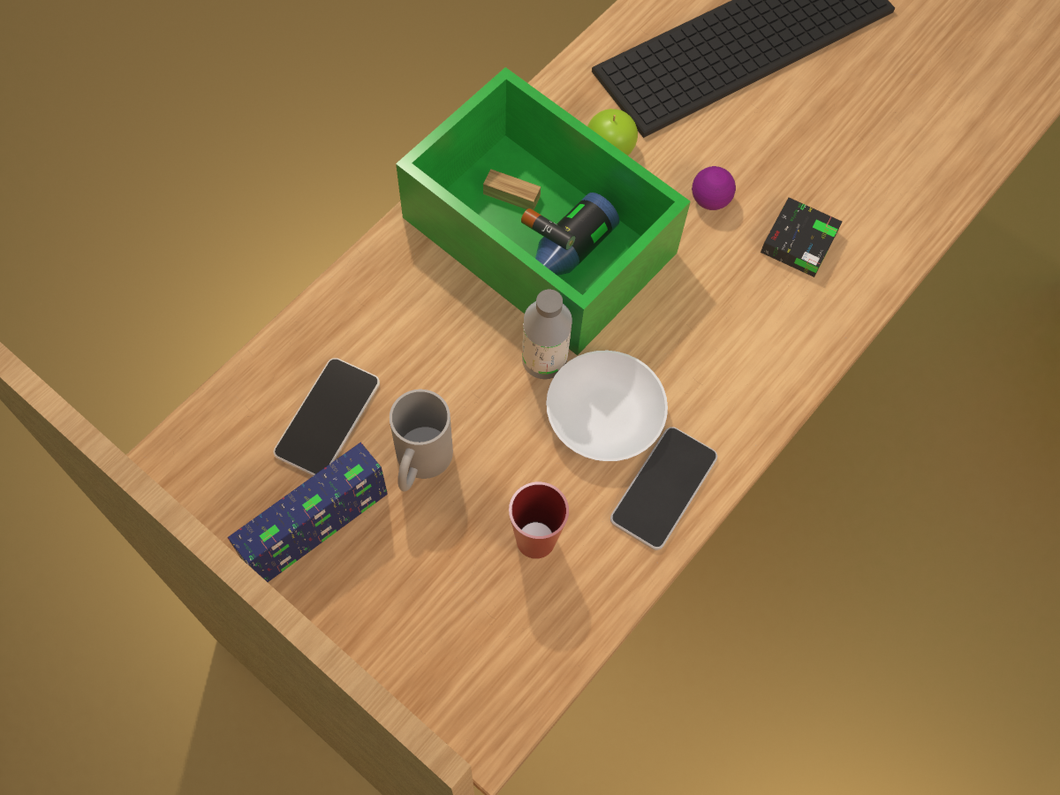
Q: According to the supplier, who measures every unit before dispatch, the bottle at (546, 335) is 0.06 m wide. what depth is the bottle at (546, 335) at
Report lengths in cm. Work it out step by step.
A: True size = 6.0 cm (from the question)
Edge pixels: (523, 332), (570, 336)
Size in pixels = √((570 − 523)² + (336 − 332)²) = 47 px
Focal length ≈ 1220 px
Distance = focal length × true size / size in pixels = 1220 × 6.0 / 47 = 155.7 cm
